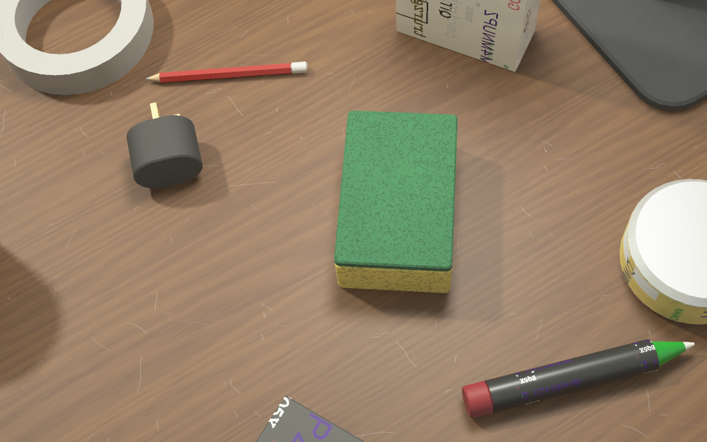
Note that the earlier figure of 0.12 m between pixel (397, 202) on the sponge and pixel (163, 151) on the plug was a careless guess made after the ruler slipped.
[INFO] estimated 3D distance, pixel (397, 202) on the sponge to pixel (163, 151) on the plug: 0.154 m
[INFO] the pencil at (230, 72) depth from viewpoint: 0.715 m
